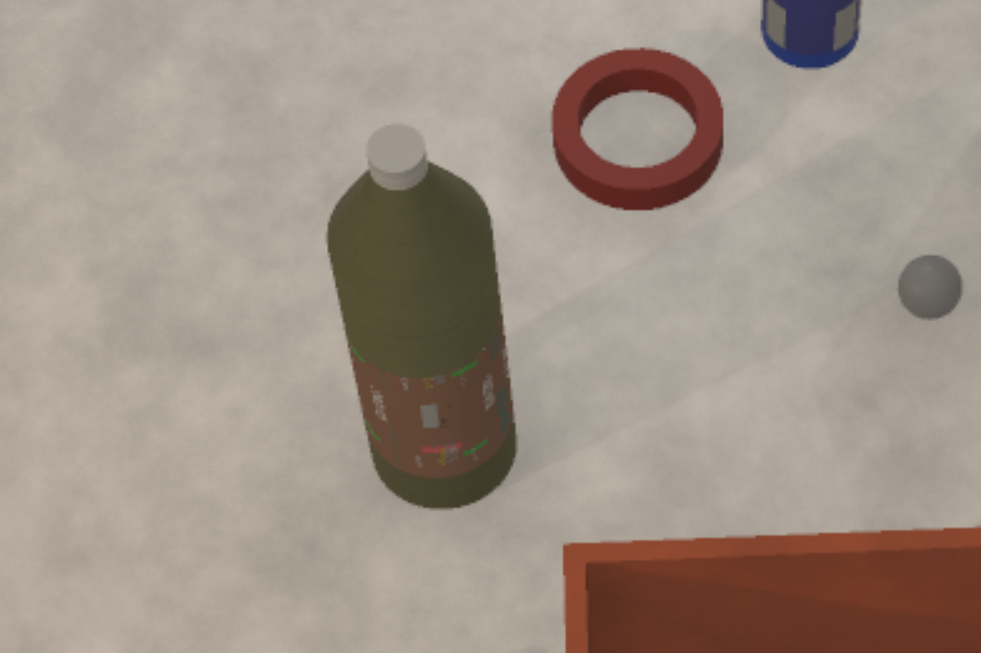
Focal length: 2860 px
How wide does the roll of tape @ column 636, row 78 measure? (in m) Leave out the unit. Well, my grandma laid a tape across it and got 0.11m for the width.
0.11
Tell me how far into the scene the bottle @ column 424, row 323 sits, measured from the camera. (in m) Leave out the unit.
1.58
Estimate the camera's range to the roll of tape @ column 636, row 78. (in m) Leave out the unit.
1.91
